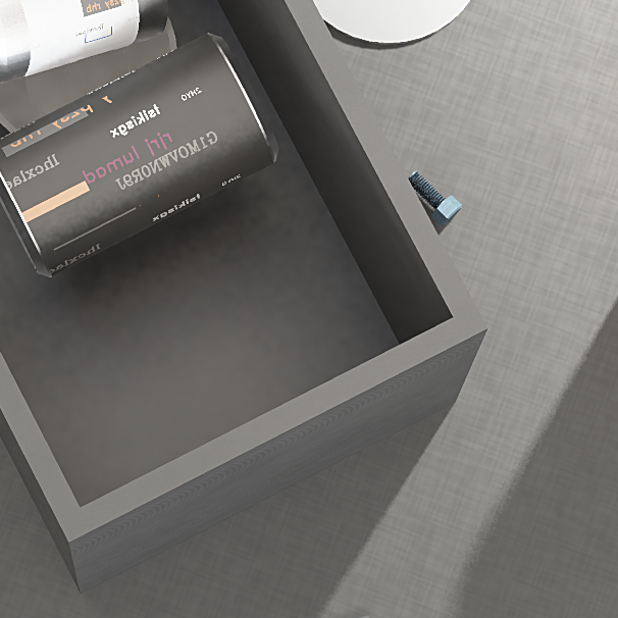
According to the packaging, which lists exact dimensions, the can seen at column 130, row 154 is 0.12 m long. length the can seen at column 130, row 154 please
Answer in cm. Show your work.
Actual size ≈ 12.0 cm (as stated)
So the length is 12.0 cm.
